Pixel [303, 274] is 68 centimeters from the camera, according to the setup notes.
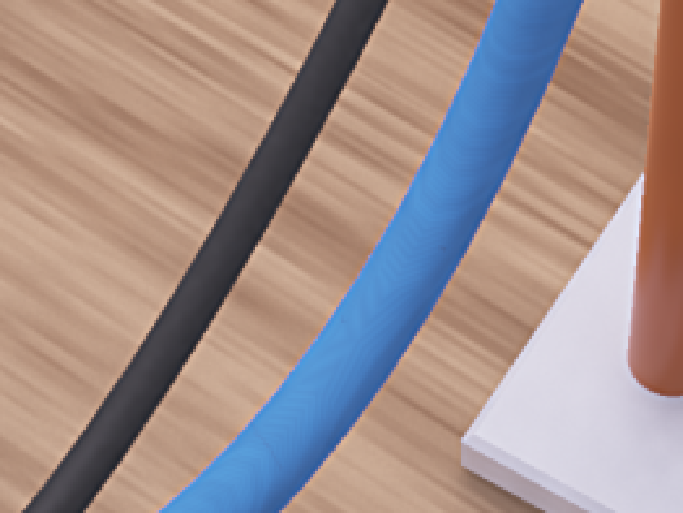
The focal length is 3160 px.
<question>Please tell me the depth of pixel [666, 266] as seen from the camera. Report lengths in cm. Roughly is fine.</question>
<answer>60</answer>
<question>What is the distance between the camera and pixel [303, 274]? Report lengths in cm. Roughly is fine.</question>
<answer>68</answer>
